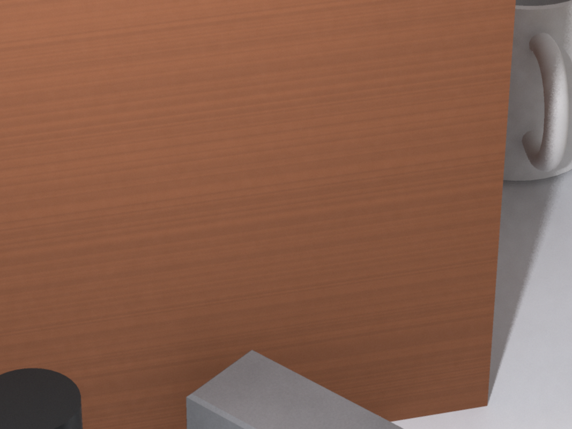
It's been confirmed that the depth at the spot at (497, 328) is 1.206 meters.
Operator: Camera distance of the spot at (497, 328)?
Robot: That's 1.206 meters.
